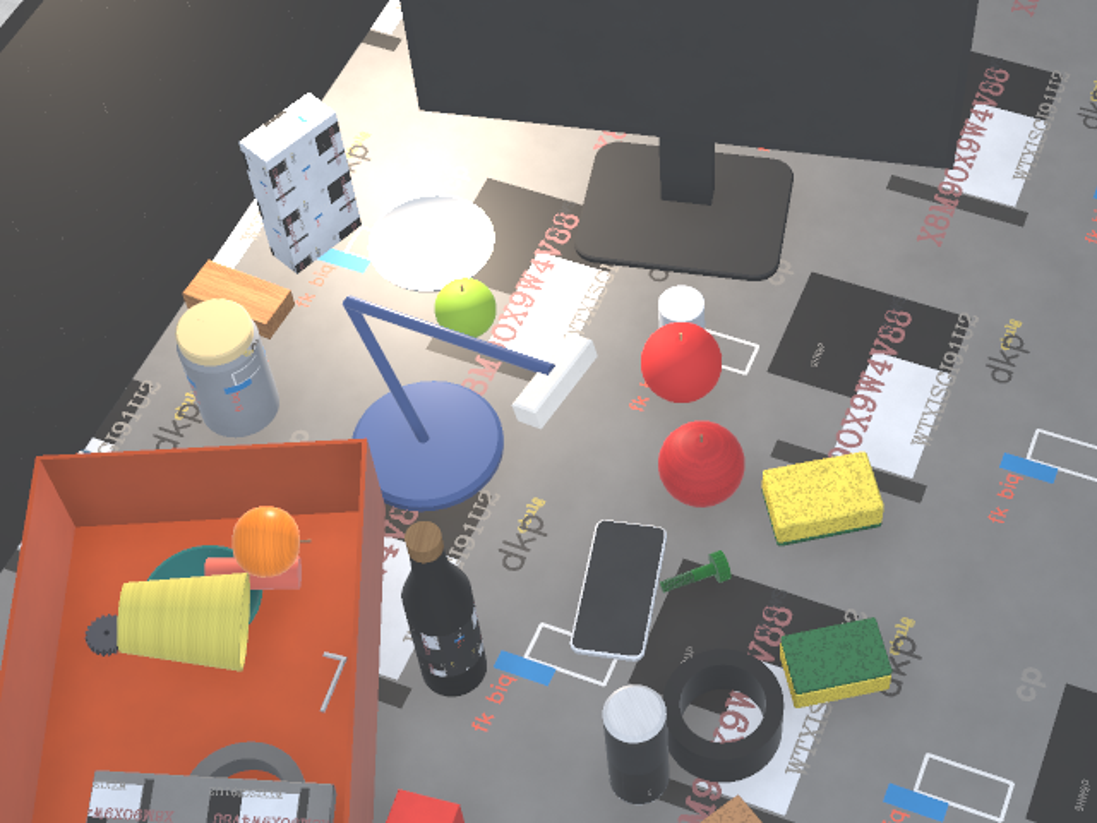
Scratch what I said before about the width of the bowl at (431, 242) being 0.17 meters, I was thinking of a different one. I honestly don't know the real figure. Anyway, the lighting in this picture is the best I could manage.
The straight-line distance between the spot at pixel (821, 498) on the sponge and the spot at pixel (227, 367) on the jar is 0.58 meters.
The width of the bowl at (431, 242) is 0.13 meters.
